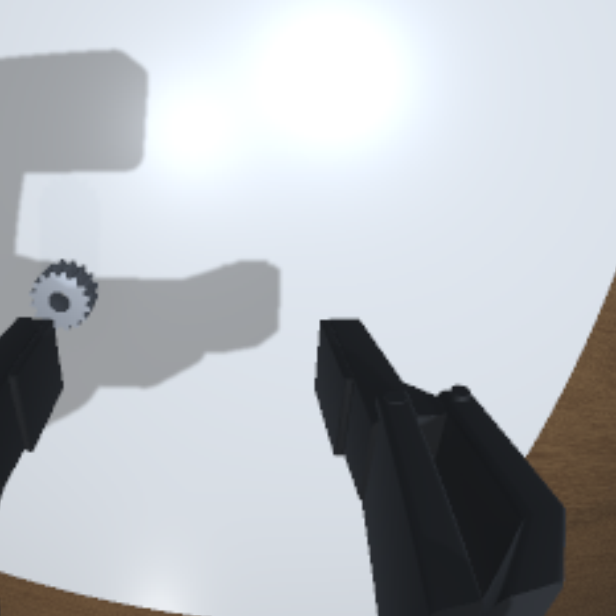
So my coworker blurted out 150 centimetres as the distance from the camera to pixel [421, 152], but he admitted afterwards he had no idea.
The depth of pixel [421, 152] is 21 centimetres.
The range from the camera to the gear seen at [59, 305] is 20 centimetres.
